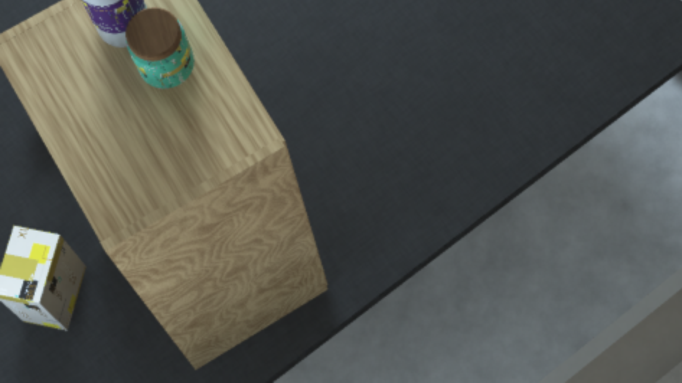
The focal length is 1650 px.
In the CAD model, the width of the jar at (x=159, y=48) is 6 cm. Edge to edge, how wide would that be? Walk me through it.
Actual span = 6.0 cm (given)
Answer: 6.0 cm
